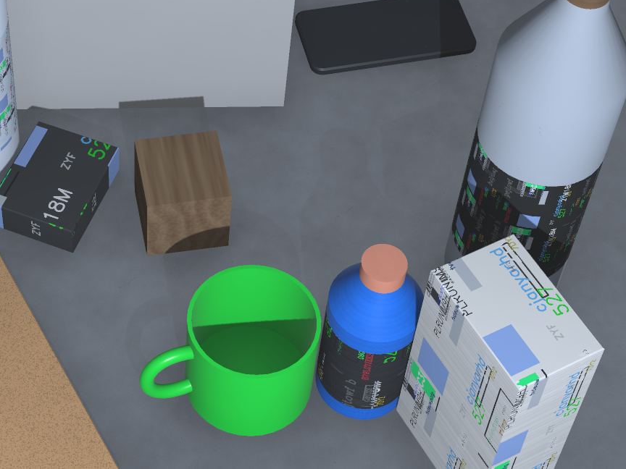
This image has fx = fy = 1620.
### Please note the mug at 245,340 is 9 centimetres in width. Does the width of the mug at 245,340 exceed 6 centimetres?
yep

